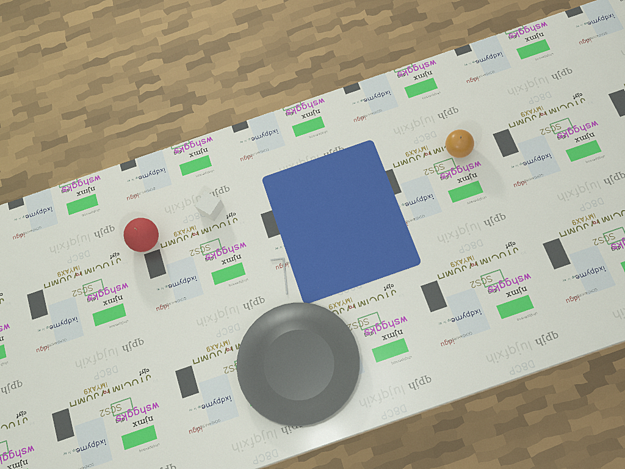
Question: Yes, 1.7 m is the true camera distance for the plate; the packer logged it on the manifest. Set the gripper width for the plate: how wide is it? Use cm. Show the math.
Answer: Distance from the camera ≈ 170.0 cm (your figure)
Endpoints: (237, 364), (359, 364)
Apparent size = 359 − 237 = 122 px
Focal length ≈ 810 px
True size = distance from the camera × apparent size / focal length = 170.0 × 122 / 810 = 25.6 cm
